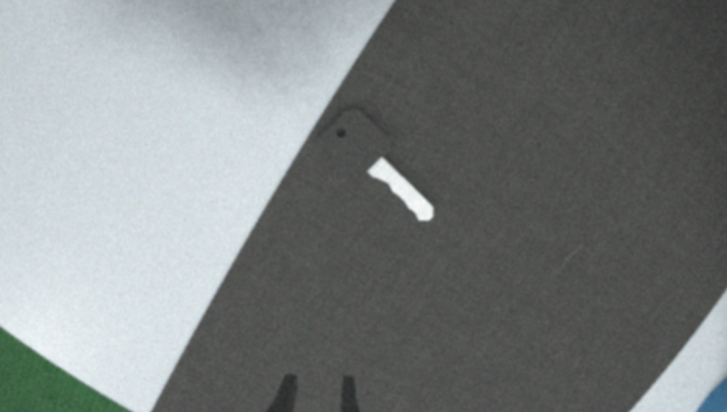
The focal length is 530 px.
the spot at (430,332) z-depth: 240 millimeters
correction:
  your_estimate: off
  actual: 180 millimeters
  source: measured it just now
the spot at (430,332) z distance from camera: 180 millimeters
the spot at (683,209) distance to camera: 169 millimeters
